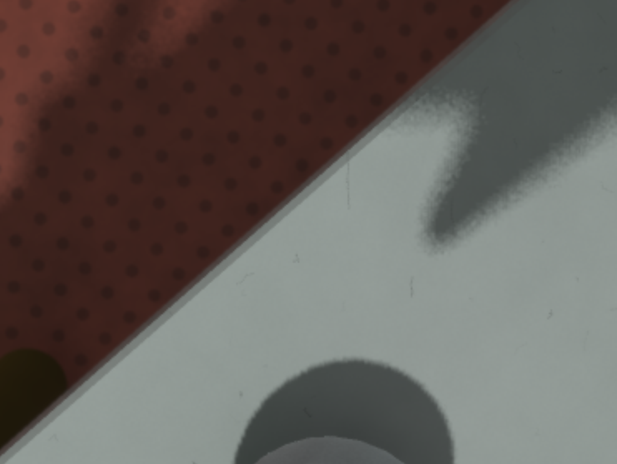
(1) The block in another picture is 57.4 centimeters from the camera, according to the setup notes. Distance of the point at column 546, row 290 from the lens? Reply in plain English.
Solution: It's about 27.3 centimeters away.
